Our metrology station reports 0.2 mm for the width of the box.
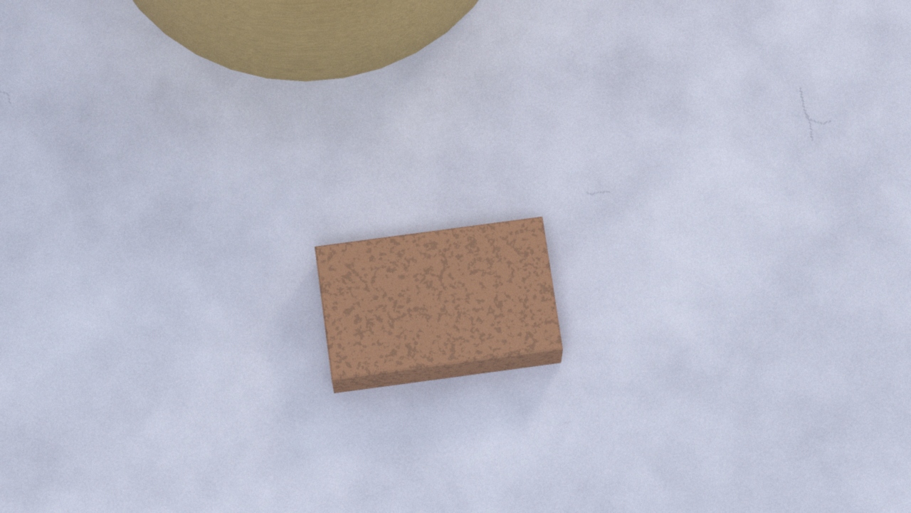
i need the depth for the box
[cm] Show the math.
0.2 mm can't be right, so I'll go by the picture.
Actual size ≈ 6.2 cm
Opposite edges: (429, 231), (449, 378)
Apparent size = √((449 - 429)² + (378 - 231)²) = 148 px
Focal length ≈ 2760 px
Depth = focal length × actual size / apparent size = 2760 × 6.2 / 148 = 115.6 cm
